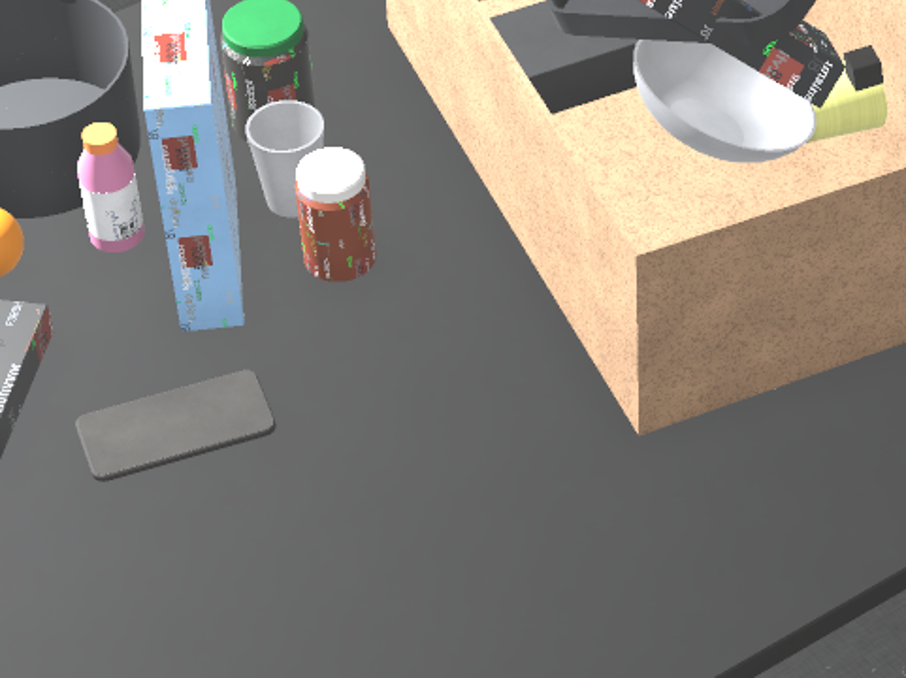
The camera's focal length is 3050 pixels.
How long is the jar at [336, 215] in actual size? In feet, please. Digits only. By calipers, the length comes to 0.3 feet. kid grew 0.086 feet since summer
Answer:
0.3
